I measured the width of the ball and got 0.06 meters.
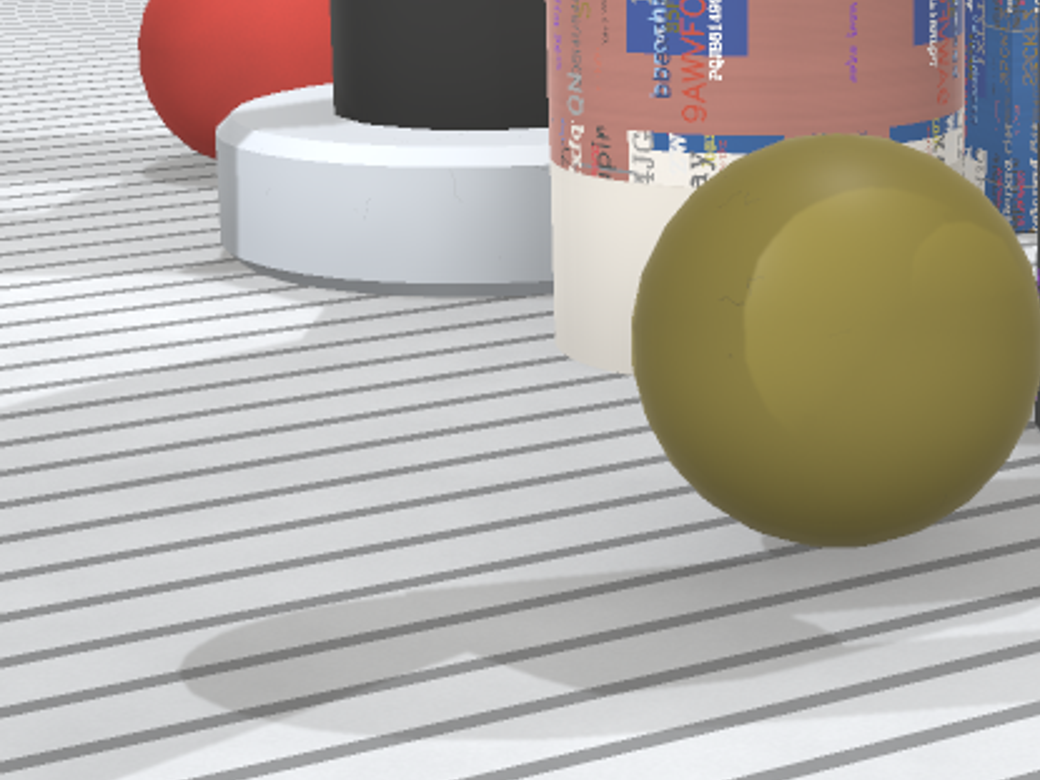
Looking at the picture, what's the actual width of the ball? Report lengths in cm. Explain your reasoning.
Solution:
Real size = 6.0 cm (your figure)
There's nothing to calculate: the width is 6.0 cm.
